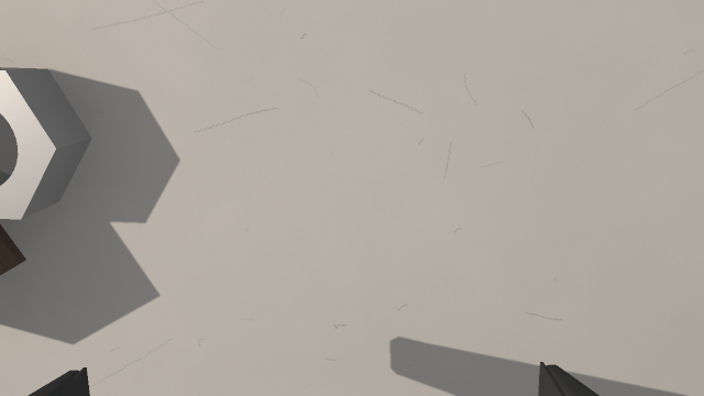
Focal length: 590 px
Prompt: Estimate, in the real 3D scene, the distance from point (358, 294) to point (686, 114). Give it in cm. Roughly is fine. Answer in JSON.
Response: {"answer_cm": 11}

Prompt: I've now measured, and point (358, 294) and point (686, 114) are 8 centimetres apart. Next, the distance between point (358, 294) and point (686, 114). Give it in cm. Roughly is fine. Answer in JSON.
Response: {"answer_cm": 8}

